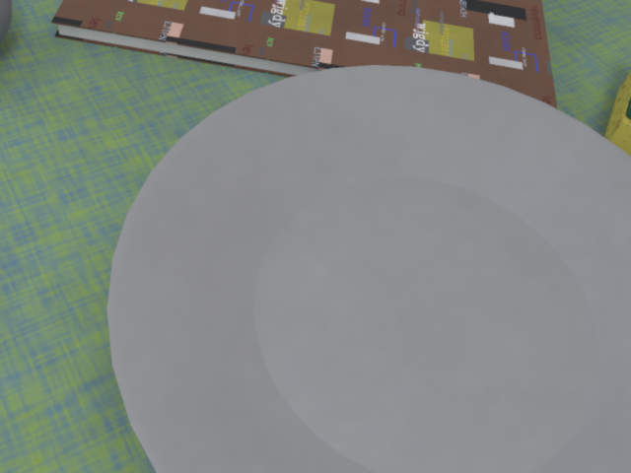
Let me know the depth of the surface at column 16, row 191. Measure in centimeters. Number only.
27.6
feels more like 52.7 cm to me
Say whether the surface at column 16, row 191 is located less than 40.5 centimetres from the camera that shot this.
yes
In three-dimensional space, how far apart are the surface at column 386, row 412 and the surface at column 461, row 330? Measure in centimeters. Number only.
4.6
